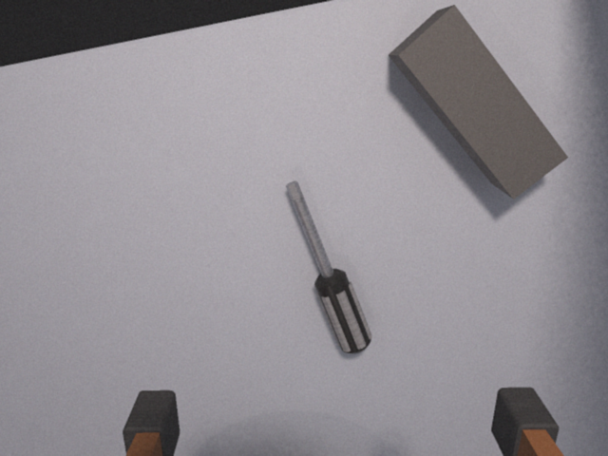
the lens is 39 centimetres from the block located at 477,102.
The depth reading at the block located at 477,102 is 39 centimetres.
